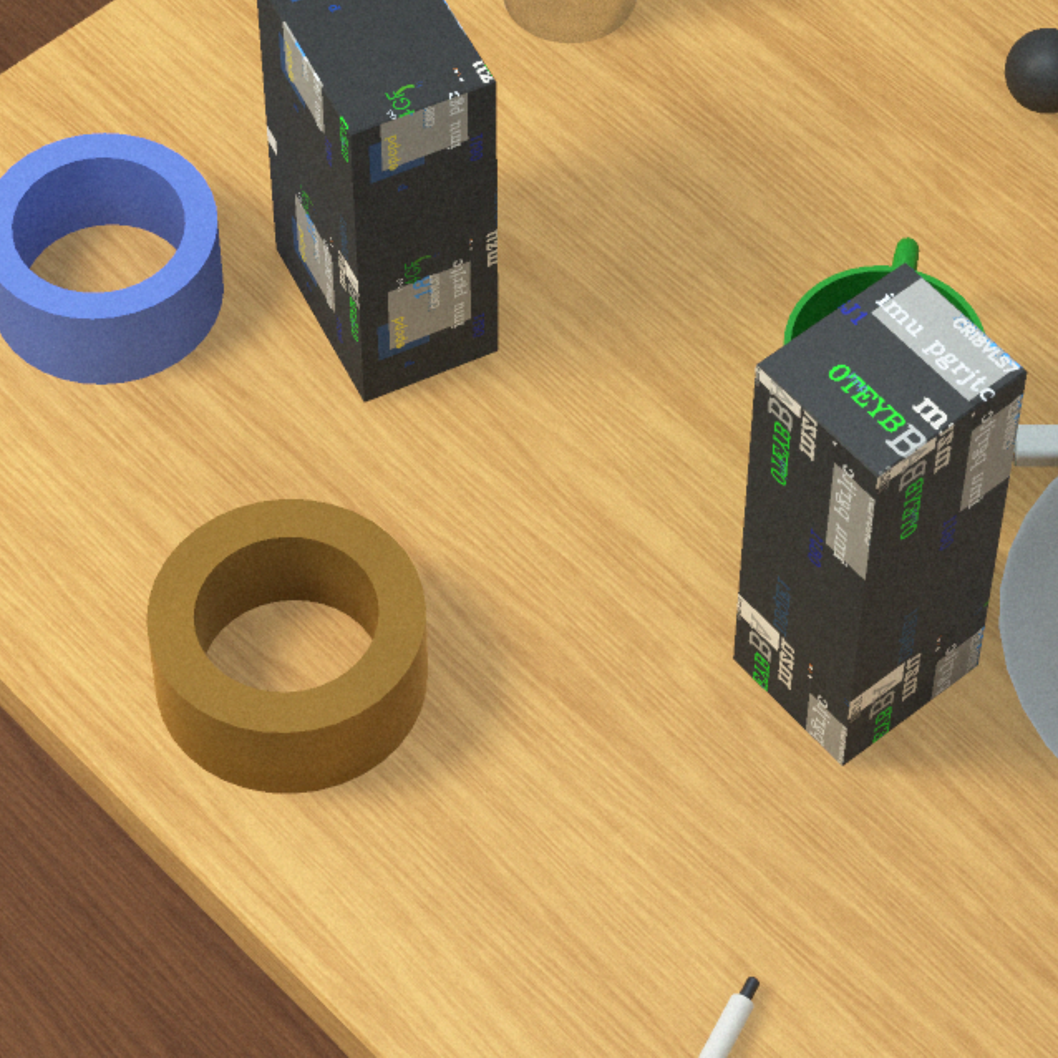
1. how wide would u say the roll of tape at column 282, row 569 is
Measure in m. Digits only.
0.11
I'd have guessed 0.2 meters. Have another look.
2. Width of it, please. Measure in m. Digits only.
0.11
